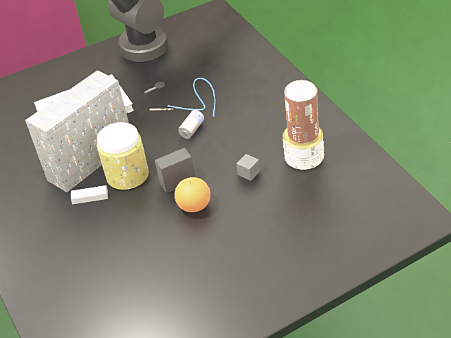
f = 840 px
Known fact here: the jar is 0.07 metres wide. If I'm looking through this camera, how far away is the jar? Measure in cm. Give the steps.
Physical span ≈ 7.0 cm (given)
Edges: (101, 161), (143, 150)
Span in the image = √((143 - 101)² + (161 - 150)²) = 43 px
Depth = focal length · physical span / span in the image = 840 · 7.0 / 43 = 136.7 cm
